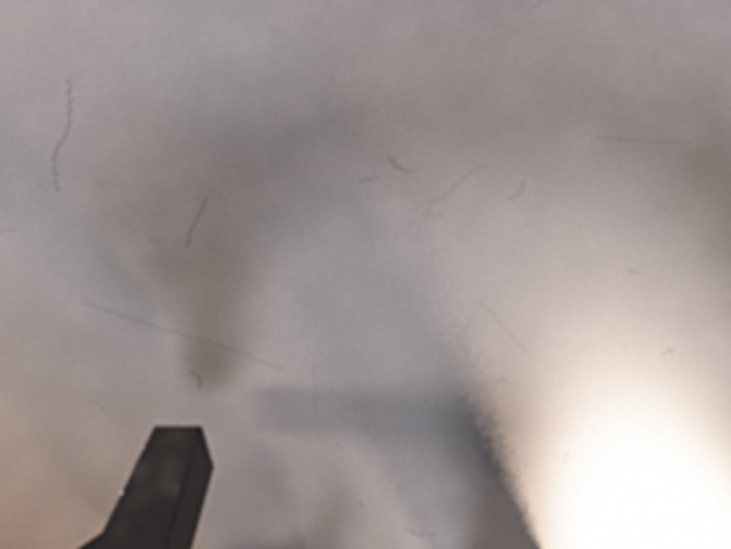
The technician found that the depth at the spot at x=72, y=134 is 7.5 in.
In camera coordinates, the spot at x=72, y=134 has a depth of 7.5 in.
